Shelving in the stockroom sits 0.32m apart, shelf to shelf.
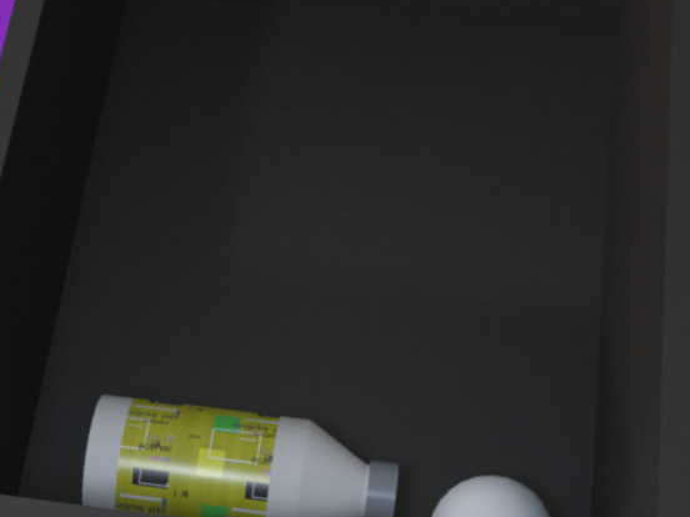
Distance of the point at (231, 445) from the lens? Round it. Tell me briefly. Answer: Maybe 0.75m.
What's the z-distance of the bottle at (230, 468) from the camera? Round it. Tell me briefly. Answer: Estimated at 0.74m.
